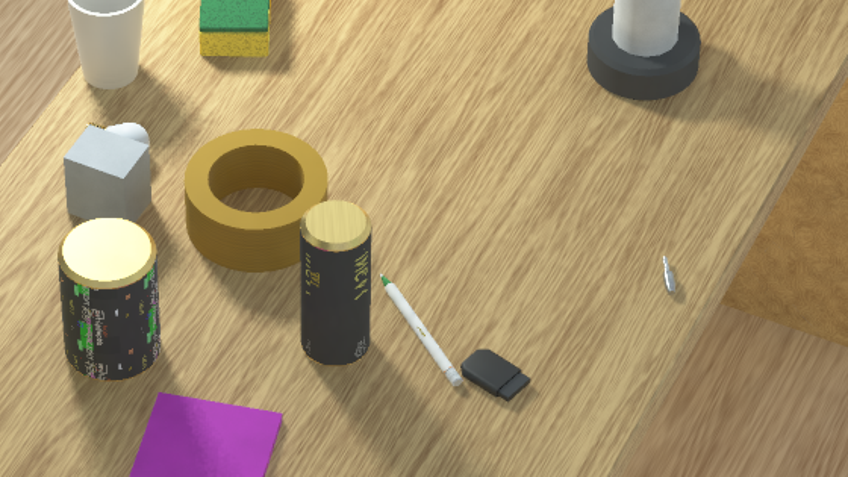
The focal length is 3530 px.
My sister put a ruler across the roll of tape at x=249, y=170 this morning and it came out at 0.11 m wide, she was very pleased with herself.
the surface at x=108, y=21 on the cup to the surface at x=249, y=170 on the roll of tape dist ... 0.17 m
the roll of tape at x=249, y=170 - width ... 0.11 m
